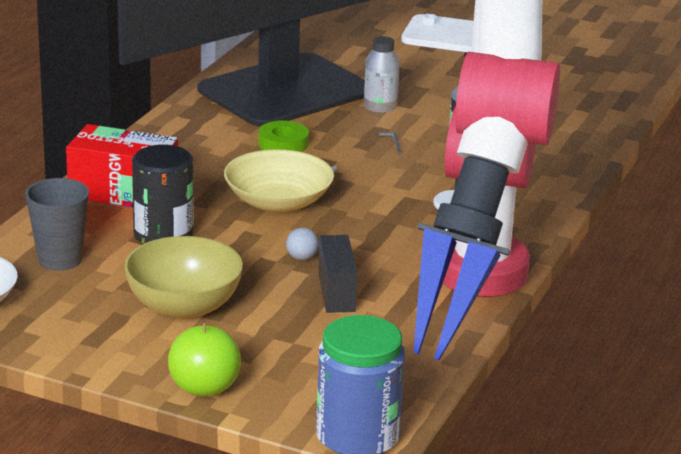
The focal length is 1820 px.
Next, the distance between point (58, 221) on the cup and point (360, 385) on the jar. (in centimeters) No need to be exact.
50cm
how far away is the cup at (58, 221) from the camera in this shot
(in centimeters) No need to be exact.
214cm
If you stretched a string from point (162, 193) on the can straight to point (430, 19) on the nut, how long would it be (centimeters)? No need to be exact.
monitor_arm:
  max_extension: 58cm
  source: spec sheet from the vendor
40cm
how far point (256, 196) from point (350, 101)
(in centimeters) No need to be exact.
39cm
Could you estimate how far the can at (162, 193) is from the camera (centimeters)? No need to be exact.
219cm
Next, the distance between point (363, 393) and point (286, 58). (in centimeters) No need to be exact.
92cm
